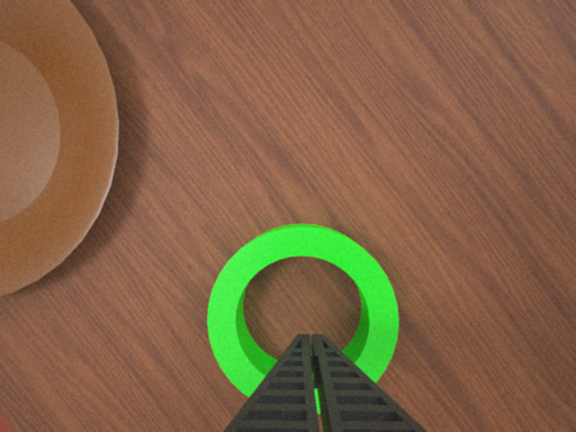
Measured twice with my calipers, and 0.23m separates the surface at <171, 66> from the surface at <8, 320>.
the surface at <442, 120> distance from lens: 0.229m
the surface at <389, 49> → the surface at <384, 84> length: 0.024m
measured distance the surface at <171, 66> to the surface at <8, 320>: 0.23m
